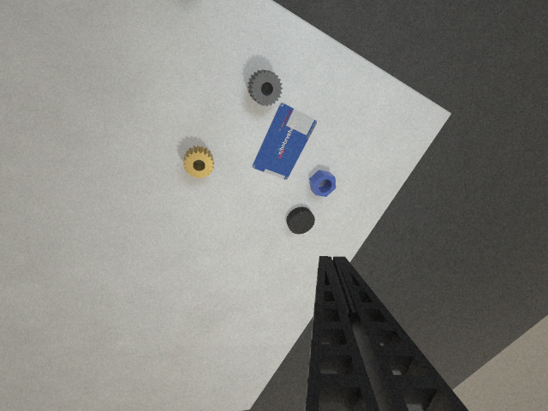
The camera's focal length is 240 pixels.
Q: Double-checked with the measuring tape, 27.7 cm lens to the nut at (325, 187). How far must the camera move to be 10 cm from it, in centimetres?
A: That would be 17.7 cm.
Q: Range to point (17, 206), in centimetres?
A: Point (17, 206) sits 20.8 cm from the camera.
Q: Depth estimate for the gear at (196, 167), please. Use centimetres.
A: The z-distance from the camera to the gear at (196, 167) is 22.1 cm.
